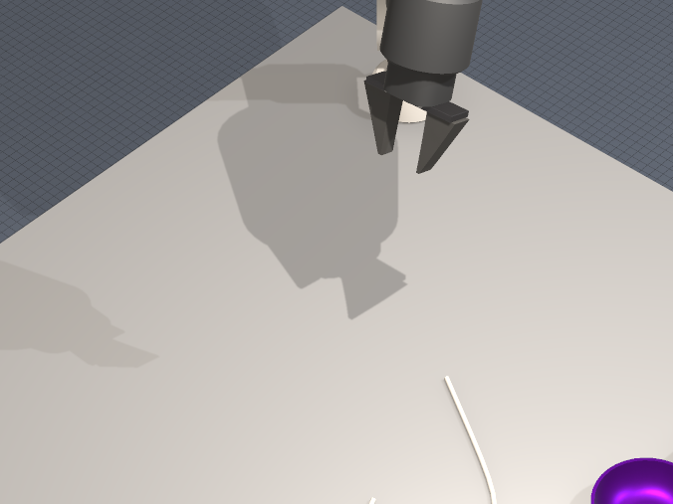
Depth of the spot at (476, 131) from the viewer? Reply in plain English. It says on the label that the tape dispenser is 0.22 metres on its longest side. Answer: The spot at (476, 131) sits 2.35 metres from the camera.
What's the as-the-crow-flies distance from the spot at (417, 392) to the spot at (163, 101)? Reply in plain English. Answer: The vector from the spot at (417, 392) to the spot at (163, 101) has a length of 1.48 metres.
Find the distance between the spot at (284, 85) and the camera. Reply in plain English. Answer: The distance between the lens and the spot at (284, 85) is 2.41 metres.
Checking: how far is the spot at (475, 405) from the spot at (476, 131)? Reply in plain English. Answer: The distance from the spot at (475, 405) to the spot at (476, 131) is 0.36 metres.
